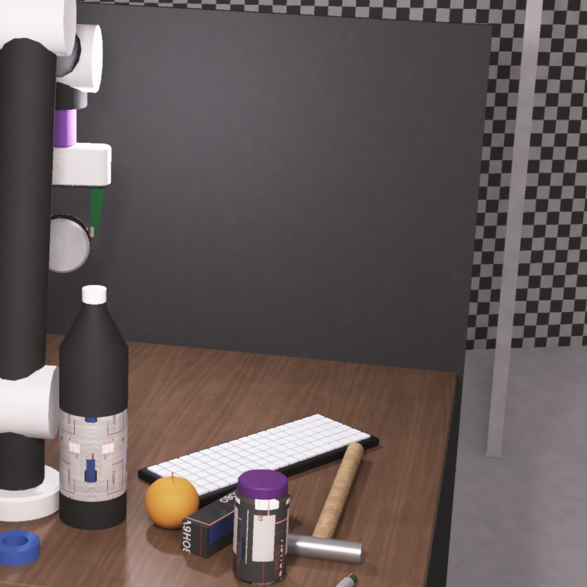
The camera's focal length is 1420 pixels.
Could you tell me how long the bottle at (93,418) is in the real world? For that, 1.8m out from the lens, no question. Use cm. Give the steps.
Depth = 180.0 cm (your figure)
Edges: (93, 285), (93, 529)
Apparent size = 529 - 285 = 244 px
Actual size = depth * apparent size / focal length = 180.0 * 244 / 1420 = 30.9 cm
